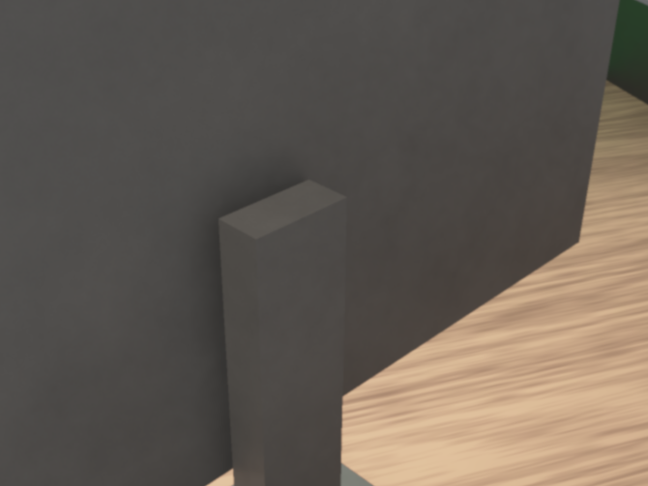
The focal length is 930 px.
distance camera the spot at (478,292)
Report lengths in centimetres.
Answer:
60.3 cm.
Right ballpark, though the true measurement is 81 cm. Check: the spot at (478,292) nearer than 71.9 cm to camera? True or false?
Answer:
False.
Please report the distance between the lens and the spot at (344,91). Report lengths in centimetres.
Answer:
58.6 cm.
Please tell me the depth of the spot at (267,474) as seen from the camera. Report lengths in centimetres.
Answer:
61.8 cm.
